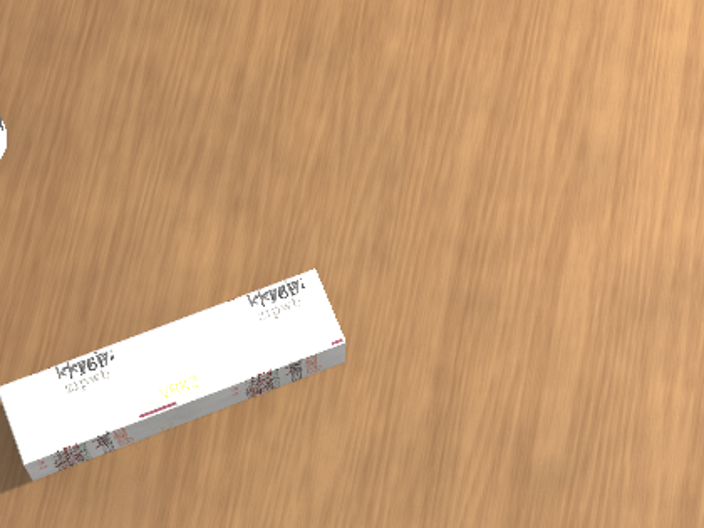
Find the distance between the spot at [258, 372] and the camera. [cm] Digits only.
104.2
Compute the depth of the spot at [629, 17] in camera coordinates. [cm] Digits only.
115.6
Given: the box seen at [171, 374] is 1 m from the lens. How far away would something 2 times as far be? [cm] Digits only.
200
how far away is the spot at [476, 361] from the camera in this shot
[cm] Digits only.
104.1
